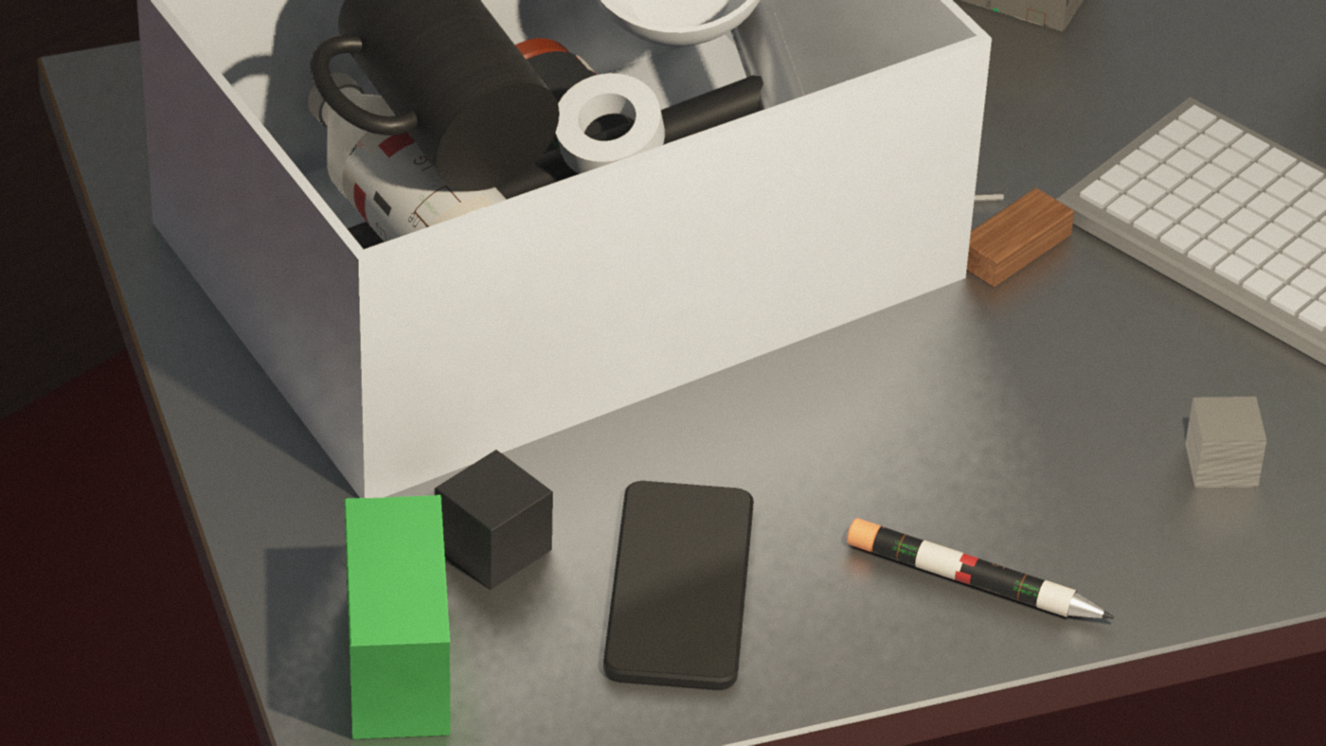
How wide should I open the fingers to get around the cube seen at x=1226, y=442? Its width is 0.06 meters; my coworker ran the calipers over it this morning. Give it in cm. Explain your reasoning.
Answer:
Physical size = 6.0 cm (as stated)
There's nothing to calculate: the width is 6.0 cm.
